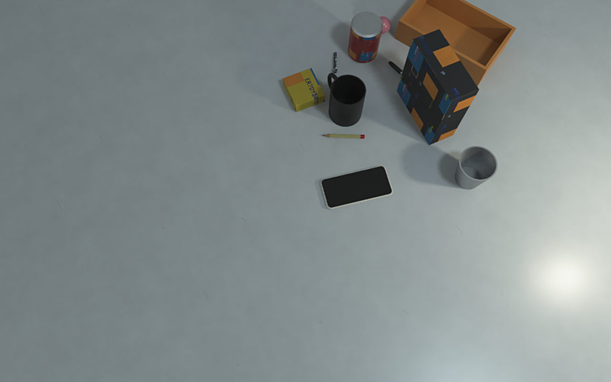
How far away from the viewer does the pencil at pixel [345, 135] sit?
approx. 48 in

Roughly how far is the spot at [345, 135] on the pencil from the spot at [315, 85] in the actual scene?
approx. 6 in

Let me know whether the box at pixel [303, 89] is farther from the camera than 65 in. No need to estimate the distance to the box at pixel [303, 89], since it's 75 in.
yes

